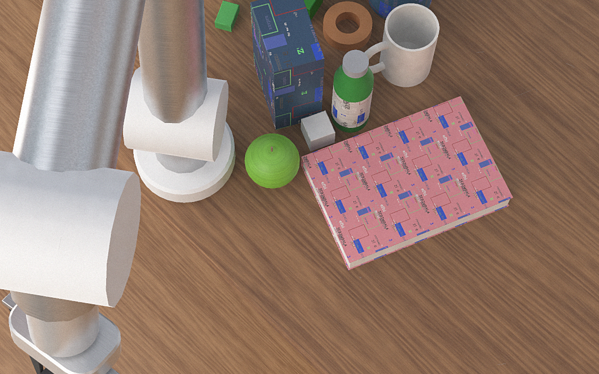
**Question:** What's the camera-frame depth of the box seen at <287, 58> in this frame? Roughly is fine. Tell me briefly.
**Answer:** 1.34m, roughly.

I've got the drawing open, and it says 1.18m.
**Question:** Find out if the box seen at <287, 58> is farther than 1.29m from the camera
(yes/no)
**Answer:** No.

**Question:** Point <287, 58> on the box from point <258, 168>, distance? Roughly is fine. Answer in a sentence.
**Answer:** I get 0.13m.

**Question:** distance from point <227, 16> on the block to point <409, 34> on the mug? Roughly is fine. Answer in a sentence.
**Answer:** It comes to 0.21m.

